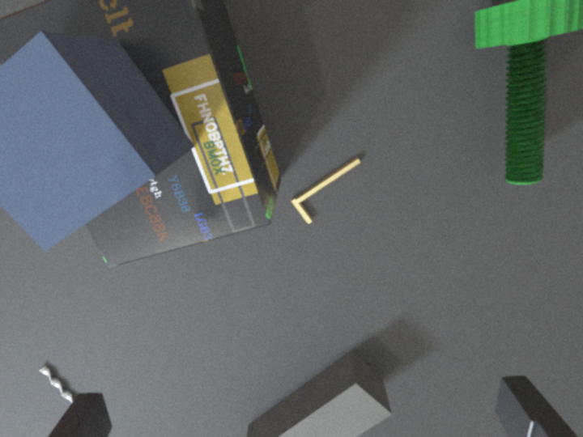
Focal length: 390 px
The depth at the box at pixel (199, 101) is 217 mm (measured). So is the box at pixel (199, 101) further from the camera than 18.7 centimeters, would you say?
Yep
